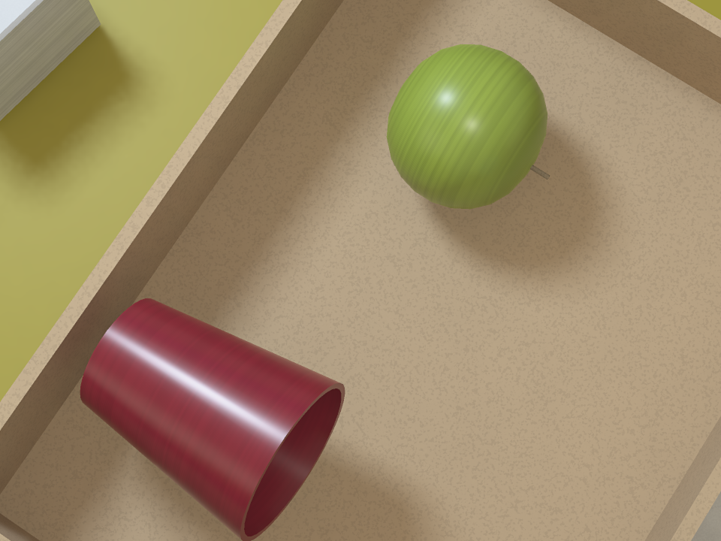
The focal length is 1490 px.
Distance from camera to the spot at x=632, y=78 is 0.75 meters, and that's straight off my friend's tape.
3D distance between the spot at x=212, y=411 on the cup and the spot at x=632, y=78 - 0.283 meters
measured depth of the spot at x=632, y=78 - 0.75 meters
